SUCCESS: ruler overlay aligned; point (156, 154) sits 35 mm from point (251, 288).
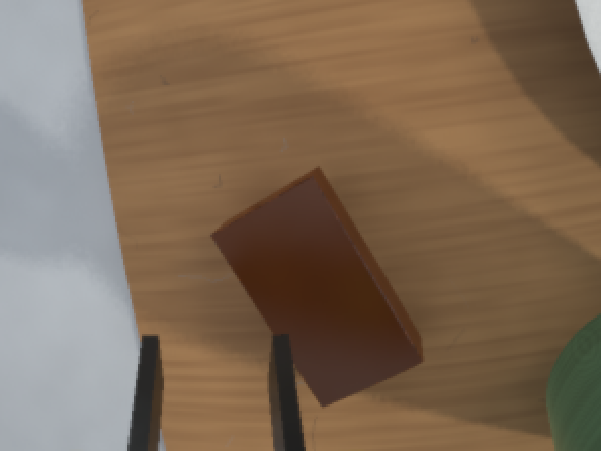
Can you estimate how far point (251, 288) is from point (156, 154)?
35 mm
